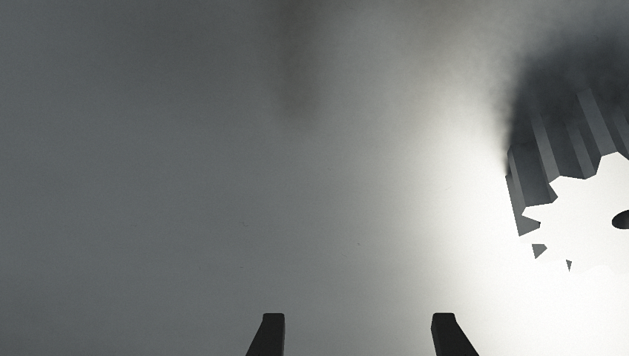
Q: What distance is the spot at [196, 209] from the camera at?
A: ~7.3 in
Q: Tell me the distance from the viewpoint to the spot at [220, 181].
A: ~6.8 in
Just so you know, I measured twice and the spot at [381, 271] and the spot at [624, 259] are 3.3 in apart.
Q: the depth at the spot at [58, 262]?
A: ~8.5 in
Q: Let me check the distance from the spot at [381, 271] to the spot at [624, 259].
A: 3.3 in
